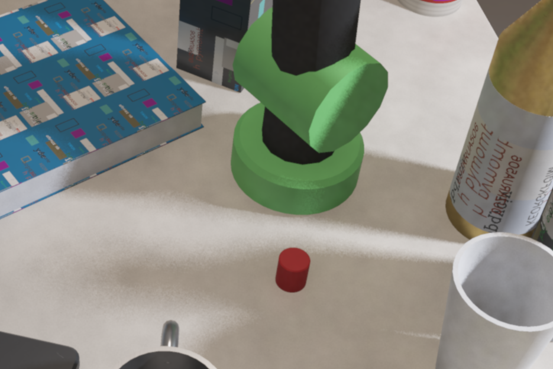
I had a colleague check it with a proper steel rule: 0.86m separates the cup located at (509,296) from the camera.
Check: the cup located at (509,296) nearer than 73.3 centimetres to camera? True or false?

false

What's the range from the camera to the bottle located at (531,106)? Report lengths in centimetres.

about 86.1 centimetres

